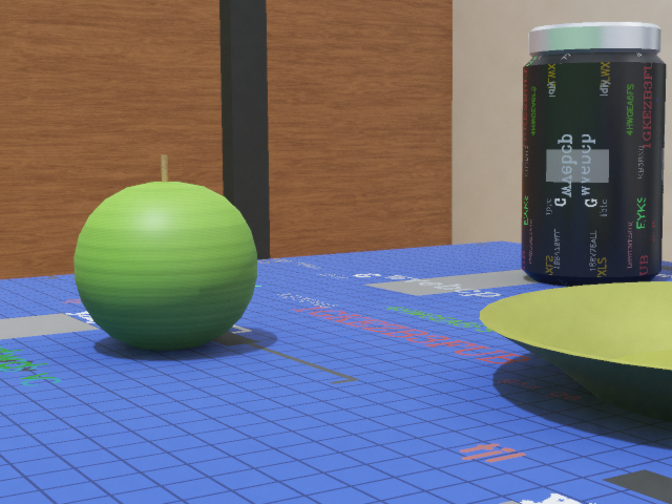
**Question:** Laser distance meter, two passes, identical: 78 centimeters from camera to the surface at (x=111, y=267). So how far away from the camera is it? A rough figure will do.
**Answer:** The z-distance from the camera to the surface at (x=111, y=267) is 78 centimeters.

